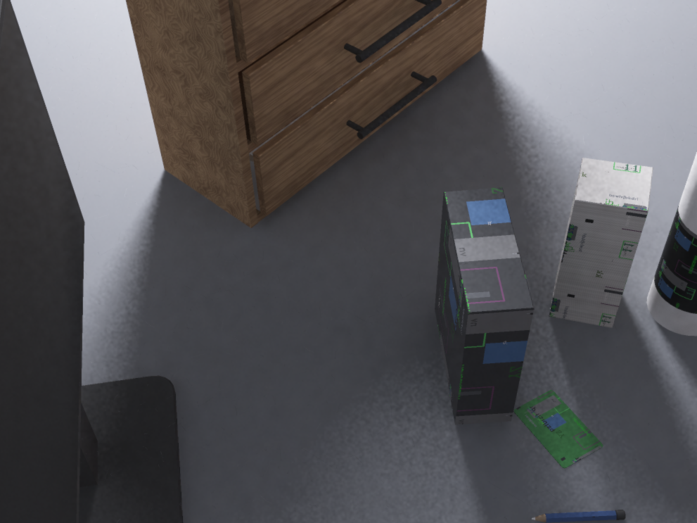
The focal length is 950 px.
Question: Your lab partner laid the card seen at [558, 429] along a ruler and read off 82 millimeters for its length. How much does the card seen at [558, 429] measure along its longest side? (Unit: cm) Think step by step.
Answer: Real span: about 8.2 cm (given)
So the length is 8.2 cm.
